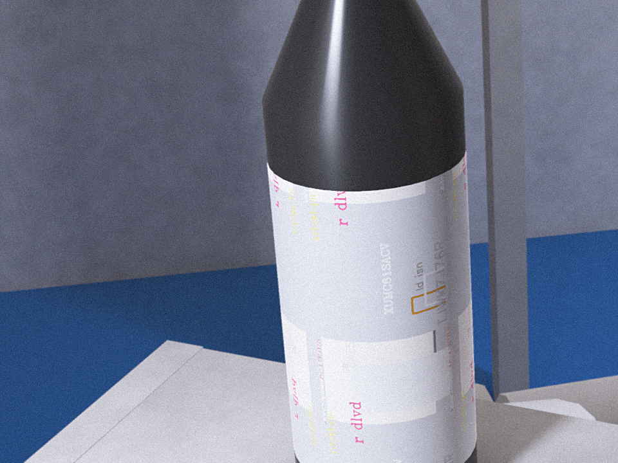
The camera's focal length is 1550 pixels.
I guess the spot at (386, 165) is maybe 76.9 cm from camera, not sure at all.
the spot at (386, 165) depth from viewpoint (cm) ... 47.7
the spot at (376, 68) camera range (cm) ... 47.2
